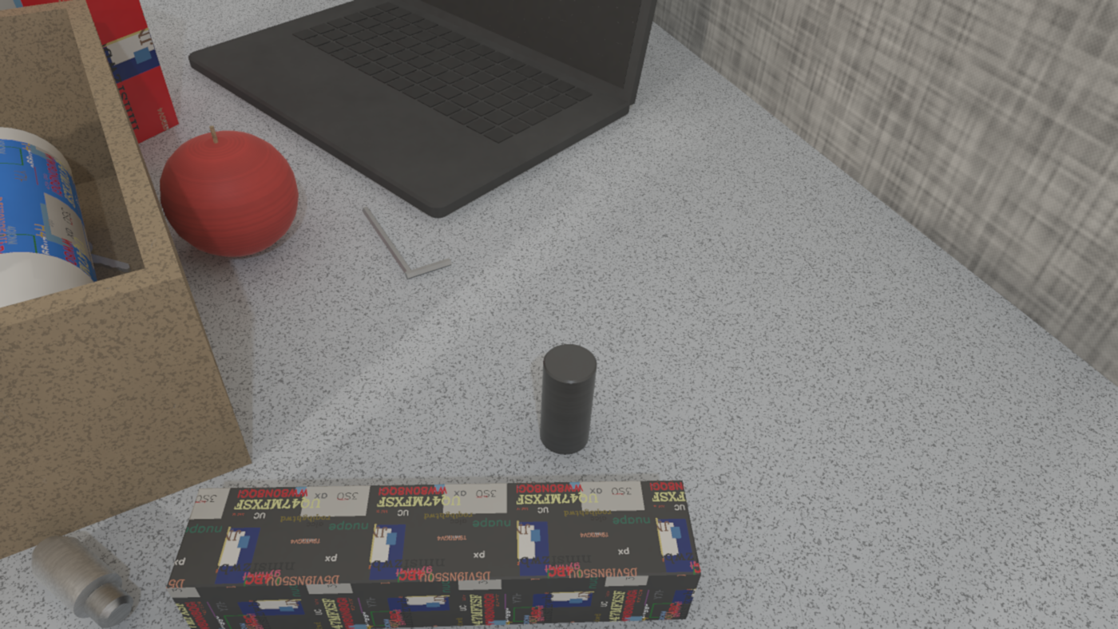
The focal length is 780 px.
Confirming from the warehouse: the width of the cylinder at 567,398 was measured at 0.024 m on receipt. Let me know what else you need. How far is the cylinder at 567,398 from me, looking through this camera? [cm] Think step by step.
Real size = 2.4 cm (your figure)
Opposite edges: (541, 397), (592, 401)
Size in pixels = sqrt((592 - 541)**2 + (401 - 397)**2) = 51 px
Depth = focal length * real size / size in pixels = 780 * 2.4 / 51 = 36.7 cm
